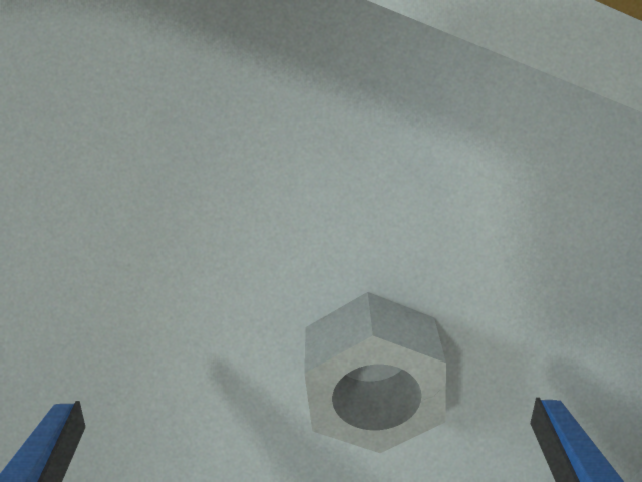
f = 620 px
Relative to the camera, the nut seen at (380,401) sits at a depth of 15.7 cm.
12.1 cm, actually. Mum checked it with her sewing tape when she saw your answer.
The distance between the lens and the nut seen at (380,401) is 12.1 cm.
